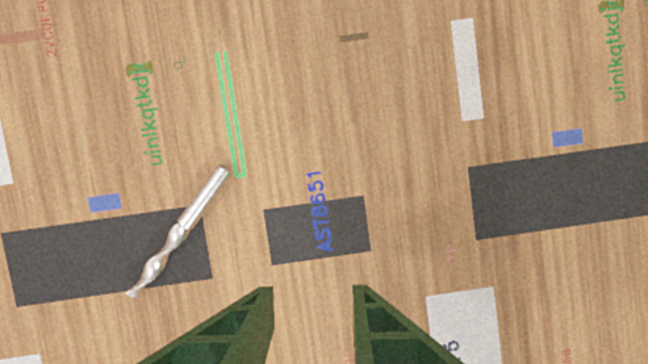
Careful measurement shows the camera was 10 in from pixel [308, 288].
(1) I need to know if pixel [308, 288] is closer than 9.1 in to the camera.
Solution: No.
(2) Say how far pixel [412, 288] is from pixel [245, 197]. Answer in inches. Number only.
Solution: 4.3
